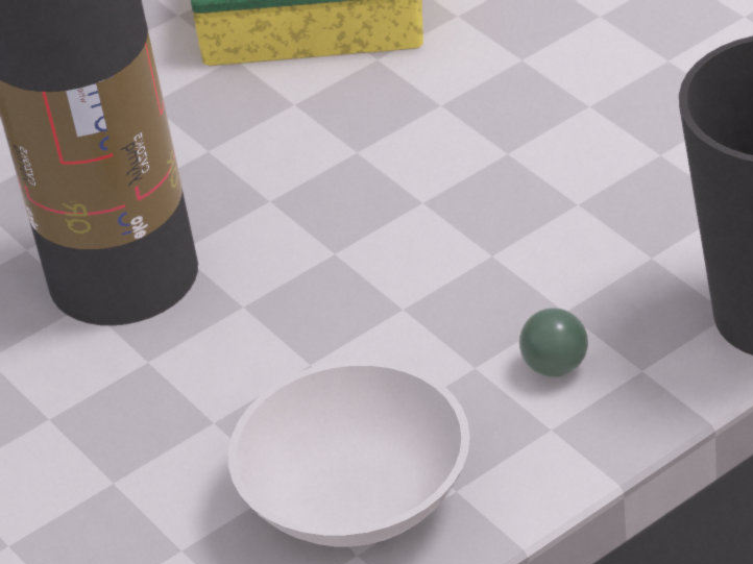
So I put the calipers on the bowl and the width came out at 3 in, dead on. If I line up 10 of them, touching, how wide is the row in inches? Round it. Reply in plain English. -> That comes to 30 in.
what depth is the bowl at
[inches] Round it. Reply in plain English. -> That's 31 in.
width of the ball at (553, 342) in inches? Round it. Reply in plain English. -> 1 in
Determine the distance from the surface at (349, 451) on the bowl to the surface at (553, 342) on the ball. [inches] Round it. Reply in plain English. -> Straight line: 3 in.
